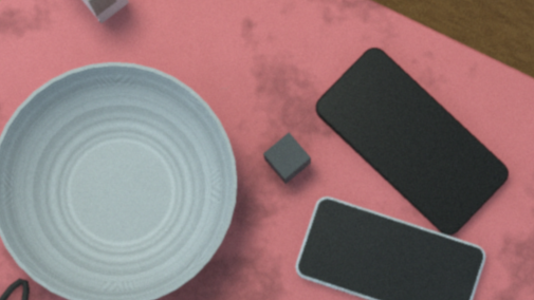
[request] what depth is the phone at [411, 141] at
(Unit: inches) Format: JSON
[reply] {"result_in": 42.1}
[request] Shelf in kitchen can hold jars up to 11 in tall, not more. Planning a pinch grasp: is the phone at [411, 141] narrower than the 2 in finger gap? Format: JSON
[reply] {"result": false}
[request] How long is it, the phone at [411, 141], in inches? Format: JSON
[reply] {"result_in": 6.1}
